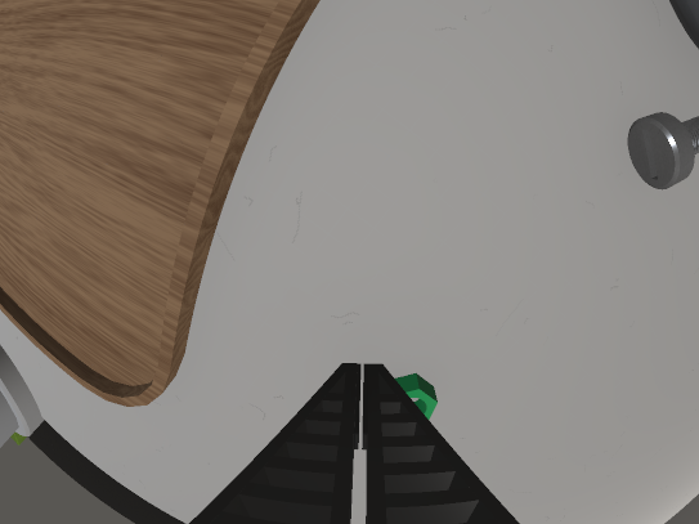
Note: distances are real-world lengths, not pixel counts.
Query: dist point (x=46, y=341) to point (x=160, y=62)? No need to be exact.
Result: 14 centimetres
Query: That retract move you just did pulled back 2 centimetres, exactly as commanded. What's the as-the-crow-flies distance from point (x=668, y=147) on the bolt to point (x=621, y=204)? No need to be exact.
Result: 3 centimetres
